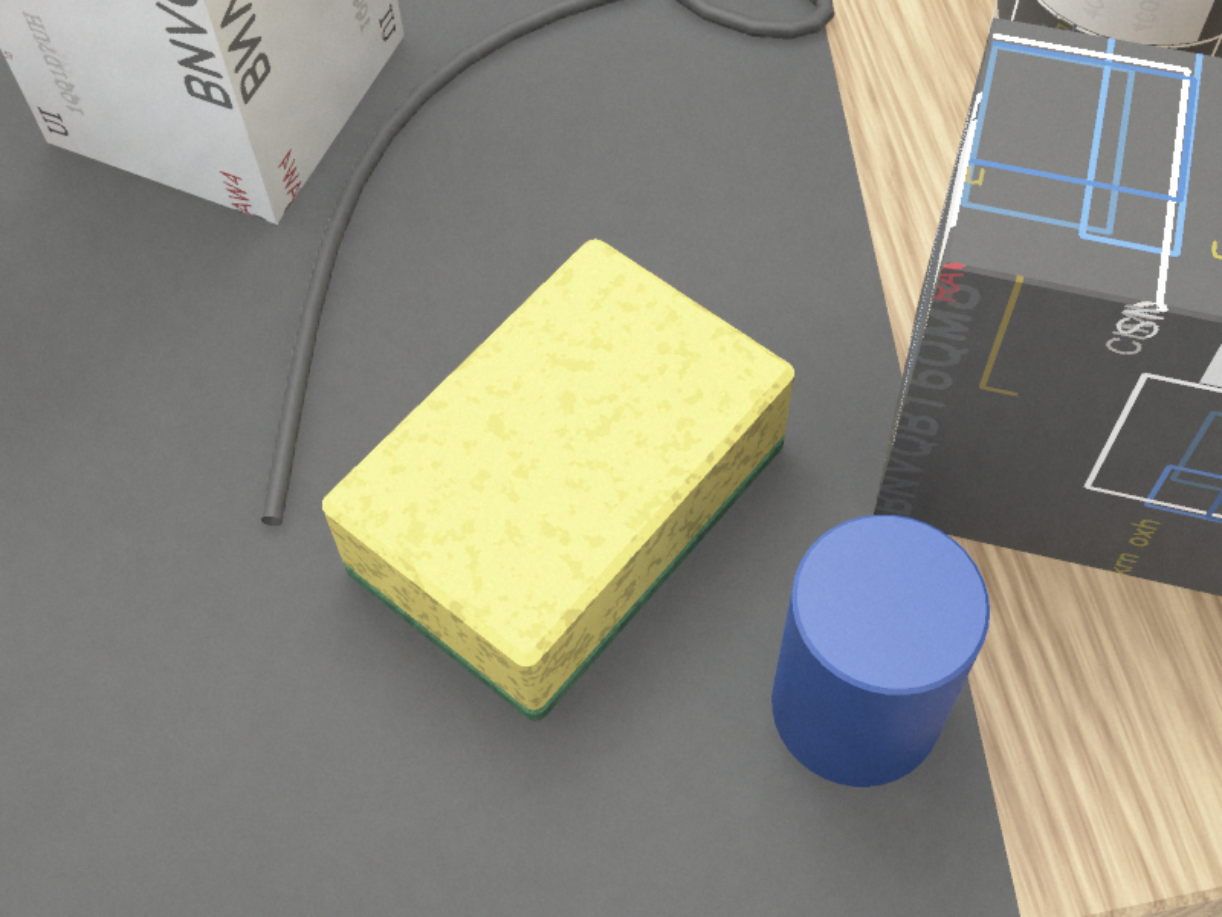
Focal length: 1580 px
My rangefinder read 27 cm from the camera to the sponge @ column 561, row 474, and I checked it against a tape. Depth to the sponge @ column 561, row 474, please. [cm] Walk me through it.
Distance ≈ 27.0 cm (as stated)
No estimate is needed, so the answer is 27.0 cm.
